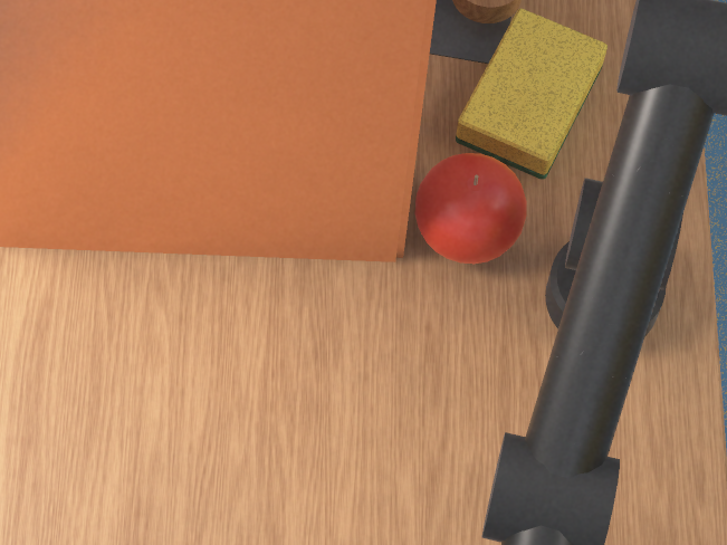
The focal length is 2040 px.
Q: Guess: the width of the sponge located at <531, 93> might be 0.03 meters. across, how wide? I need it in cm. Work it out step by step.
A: Depth ≈ 142.4 cm
Opposite edges: (486, 69), (576, 116)
Size in the image = √((576 - 486)² + (116 - 69)²) = 102 px
Real size = depth × size in the image / focal length = 142.4 × 102 / 2040 = 7.1 cm
